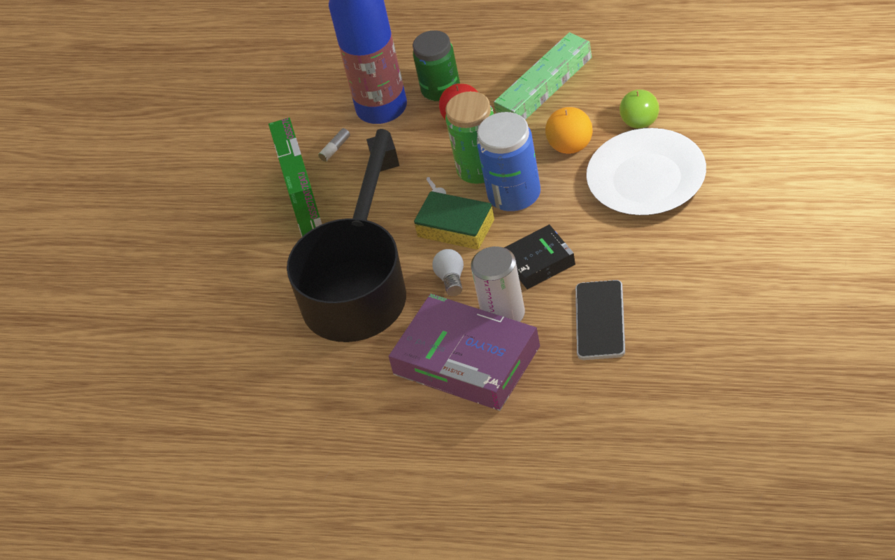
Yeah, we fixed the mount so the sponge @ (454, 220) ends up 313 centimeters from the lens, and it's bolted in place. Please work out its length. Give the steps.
Distance = 313.0 cm (your figure)
Opposite edges: (419, 212), (489, 227)
Apparent size = √((489 - 419)² + (227 - 212)²) = 72 px
Focal length ≈ 2010 px
True size = distance × apparent size / focal length = 313.0 × 72 / 2010 = 11.2 cm
